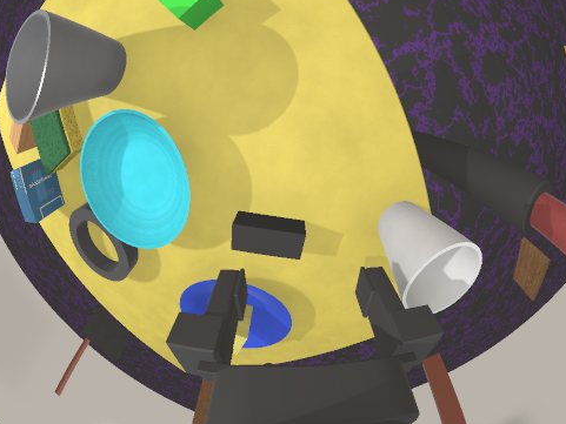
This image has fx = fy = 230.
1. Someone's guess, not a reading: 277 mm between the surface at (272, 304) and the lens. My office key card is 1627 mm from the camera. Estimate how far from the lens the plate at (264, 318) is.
roughly 268 mm
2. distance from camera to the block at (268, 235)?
roughly 187 mm
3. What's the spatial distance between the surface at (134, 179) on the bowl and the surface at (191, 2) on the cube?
roughly 167 mm
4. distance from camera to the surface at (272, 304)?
roughly 243 mm
